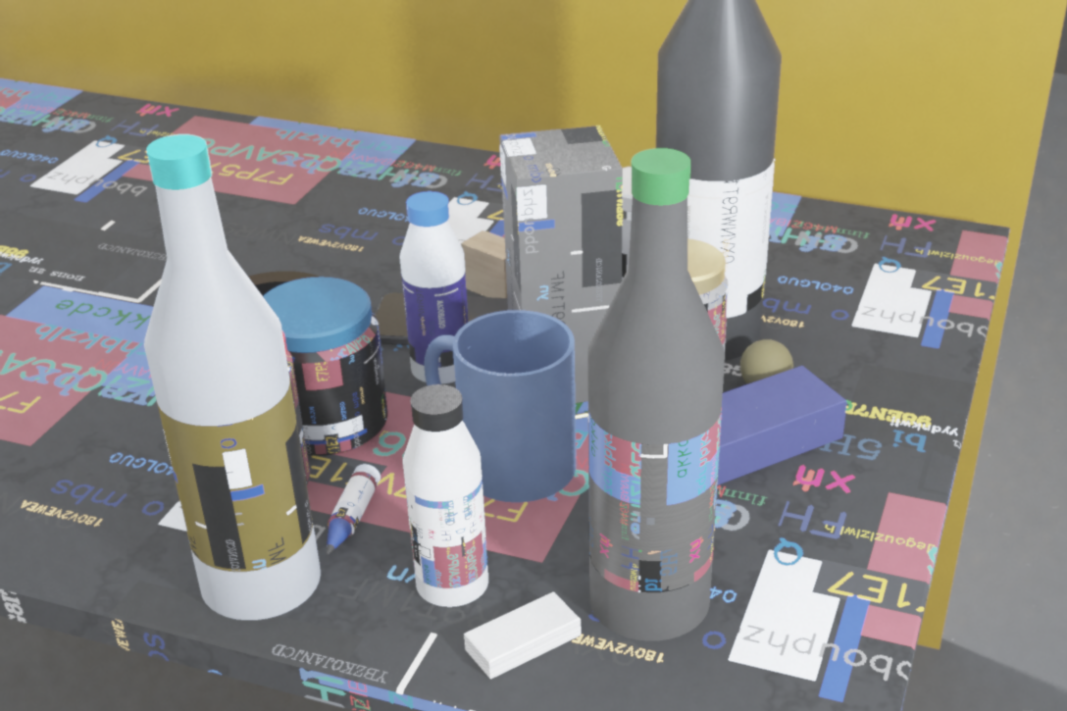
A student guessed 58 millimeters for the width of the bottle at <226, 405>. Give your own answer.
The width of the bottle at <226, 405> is 73 millimeters.
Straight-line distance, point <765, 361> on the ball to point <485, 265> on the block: 263 millimeters.
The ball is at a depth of 1056 millimeters.
